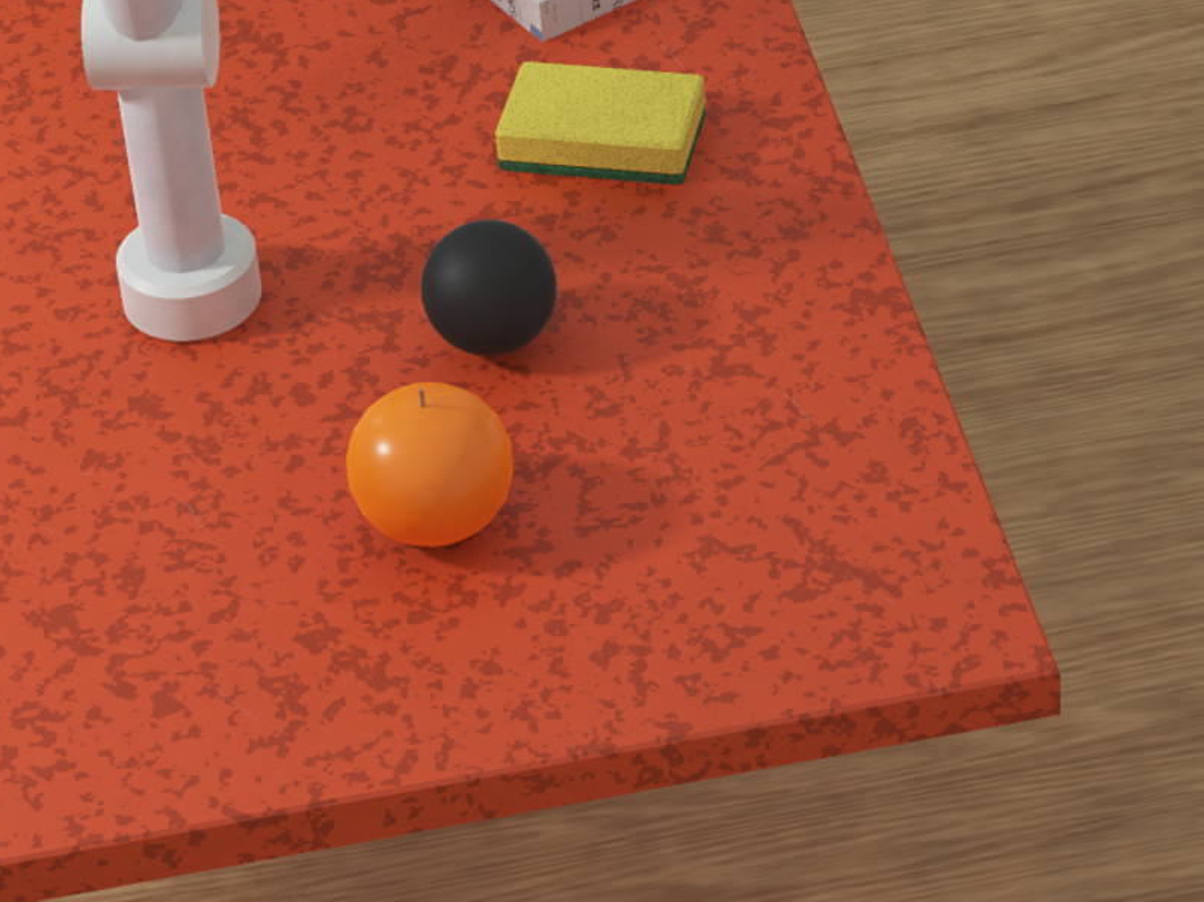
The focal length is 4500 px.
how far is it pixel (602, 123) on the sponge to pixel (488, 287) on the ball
0.17 m
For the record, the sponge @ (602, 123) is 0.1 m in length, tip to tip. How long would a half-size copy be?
0.05 m
